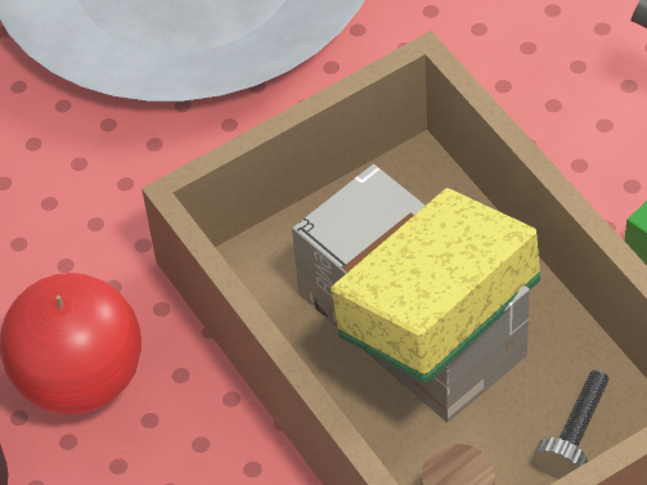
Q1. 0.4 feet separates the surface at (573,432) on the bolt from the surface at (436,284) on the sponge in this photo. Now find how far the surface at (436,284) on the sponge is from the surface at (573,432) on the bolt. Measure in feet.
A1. 0.4

